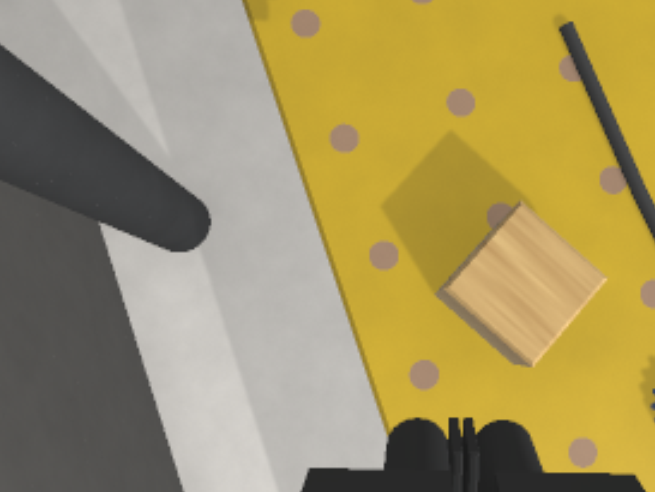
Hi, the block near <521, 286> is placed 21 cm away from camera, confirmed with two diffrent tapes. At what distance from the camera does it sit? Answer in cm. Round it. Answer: 21
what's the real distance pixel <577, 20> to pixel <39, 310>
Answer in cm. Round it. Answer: 59
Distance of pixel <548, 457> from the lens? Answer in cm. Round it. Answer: 24
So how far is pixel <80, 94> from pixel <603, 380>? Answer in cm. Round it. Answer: 88
